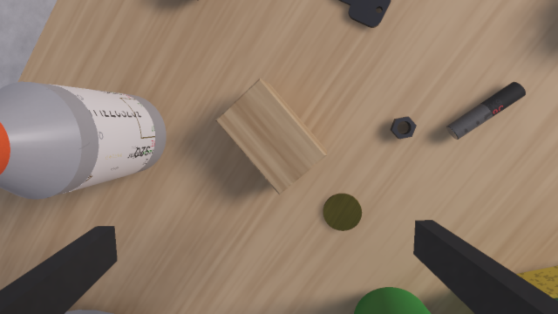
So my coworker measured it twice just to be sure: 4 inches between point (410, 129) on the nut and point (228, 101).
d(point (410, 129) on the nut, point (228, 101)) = 4 inches
